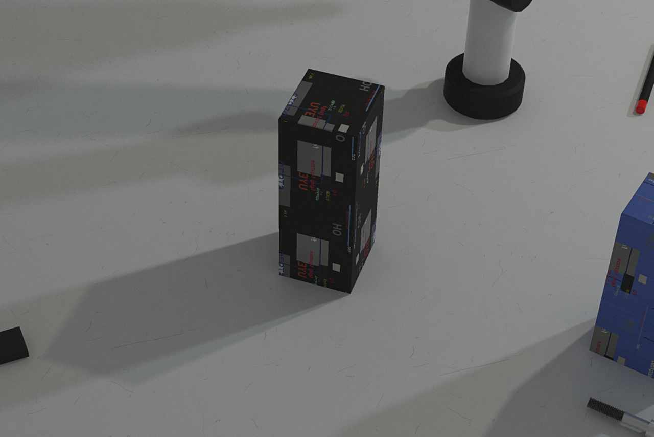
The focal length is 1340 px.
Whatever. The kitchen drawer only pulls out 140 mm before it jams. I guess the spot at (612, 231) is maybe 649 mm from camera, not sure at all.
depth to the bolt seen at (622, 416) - 1110 mm.
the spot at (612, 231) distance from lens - 1288 mm.
